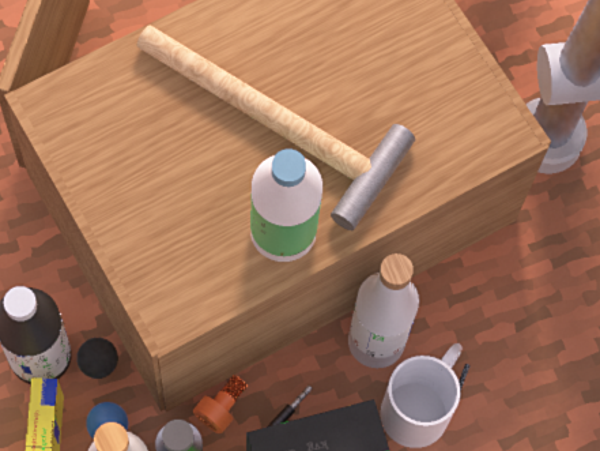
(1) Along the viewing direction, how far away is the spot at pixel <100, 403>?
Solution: 169cm.
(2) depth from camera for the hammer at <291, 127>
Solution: 159cm.
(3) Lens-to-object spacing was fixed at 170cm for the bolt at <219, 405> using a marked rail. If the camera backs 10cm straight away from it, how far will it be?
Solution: 180cm.
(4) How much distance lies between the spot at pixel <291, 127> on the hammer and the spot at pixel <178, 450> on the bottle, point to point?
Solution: 33cm.
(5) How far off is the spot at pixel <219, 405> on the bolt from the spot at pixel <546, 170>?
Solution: 45cm.
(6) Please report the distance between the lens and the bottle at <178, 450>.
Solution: 159cm.
